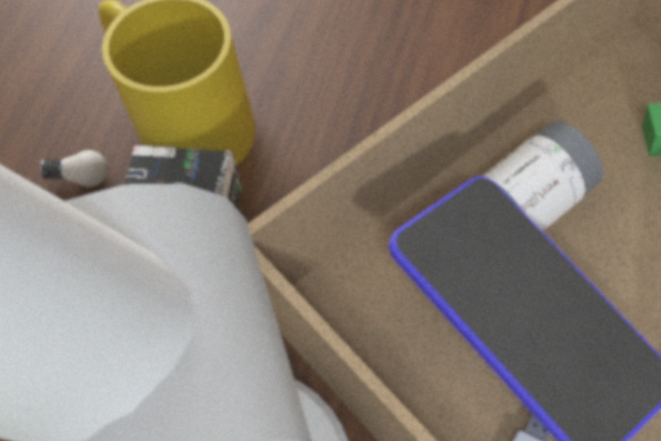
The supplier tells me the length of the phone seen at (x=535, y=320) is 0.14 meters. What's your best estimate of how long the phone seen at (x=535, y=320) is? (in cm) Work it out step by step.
Real size ≈ 14.0 cm (from the question)
So the length is 14.0 cm.
